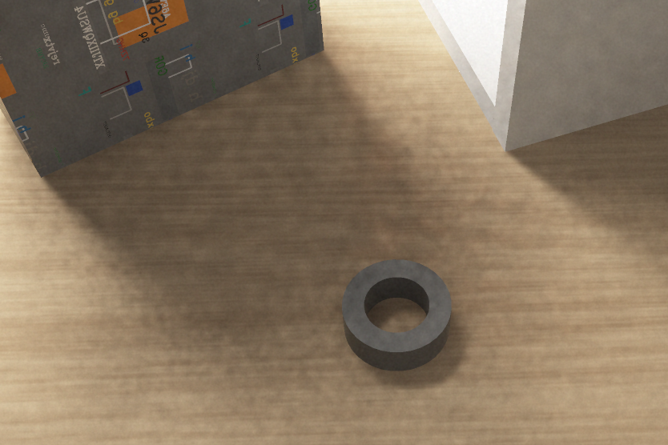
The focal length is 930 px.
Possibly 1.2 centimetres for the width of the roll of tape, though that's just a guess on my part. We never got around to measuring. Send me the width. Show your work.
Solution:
Distance from the camera ~ 44.8 cm
Edge pixels: (343, 315), (450, 315)
Apparent span = 450 - 343 = 107 px
Actual span = distance from the camera * apparent span / focal length = 44.8 * 107 / 930 = 5.2 cm
